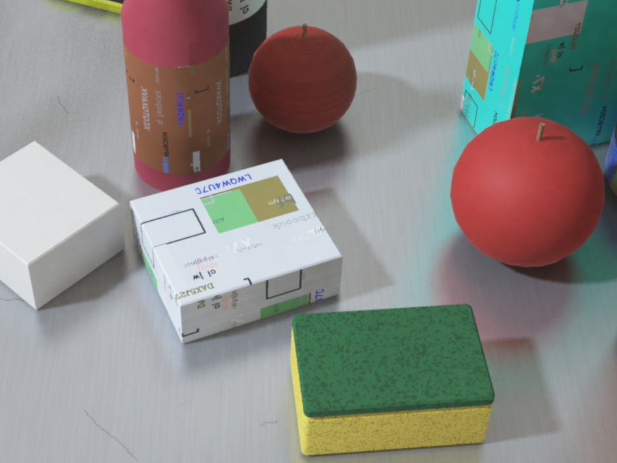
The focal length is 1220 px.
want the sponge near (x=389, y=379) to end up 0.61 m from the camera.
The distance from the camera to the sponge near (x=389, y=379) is 0.54 m.
